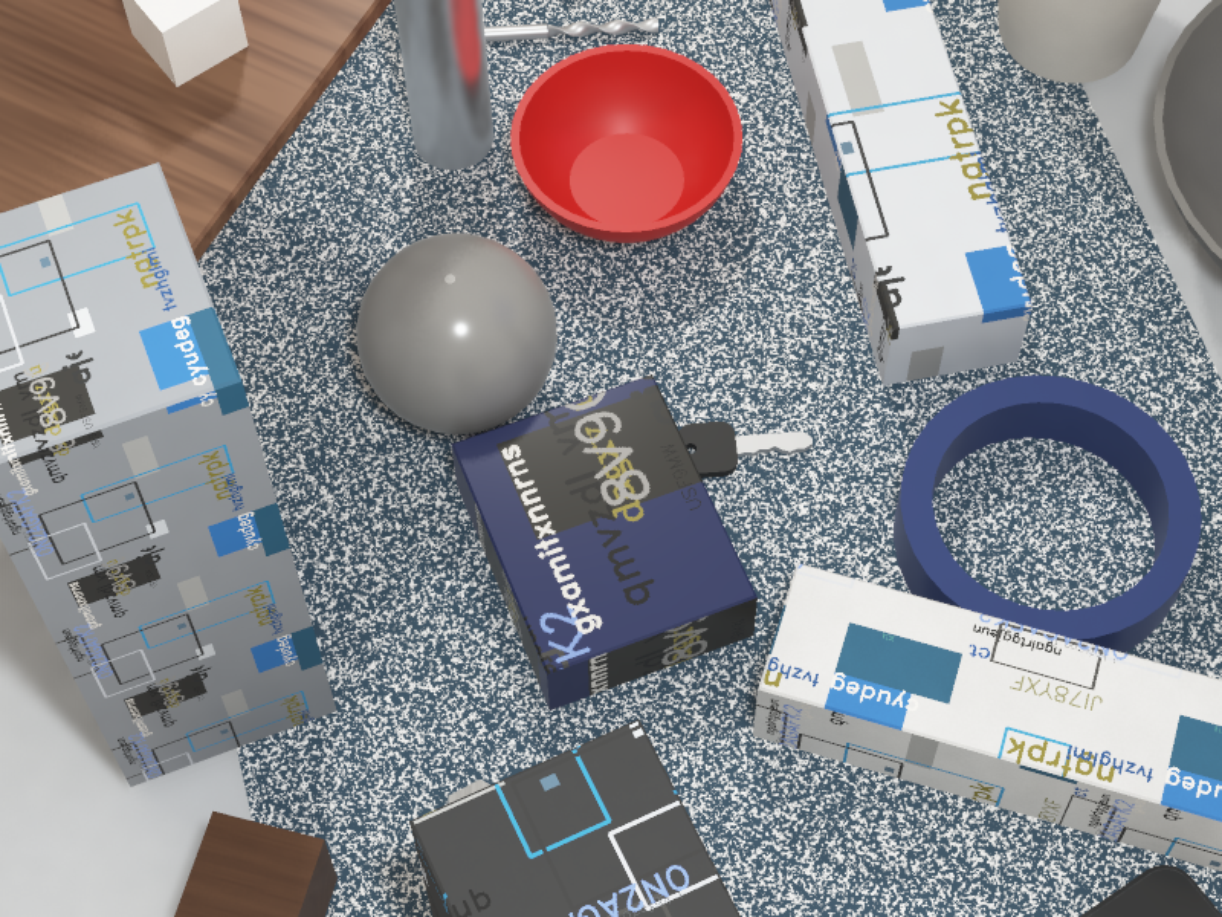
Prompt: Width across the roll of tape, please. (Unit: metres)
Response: Around 0.097 m

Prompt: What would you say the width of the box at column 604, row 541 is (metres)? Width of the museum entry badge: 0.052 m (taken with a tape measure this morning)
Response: Around 0.073 m

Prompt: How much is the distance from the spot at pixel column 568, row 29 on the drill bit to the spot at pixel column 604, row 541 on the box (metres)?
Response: Around 0.229 m

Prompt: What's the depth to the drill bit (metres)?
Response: Around 0.886 m

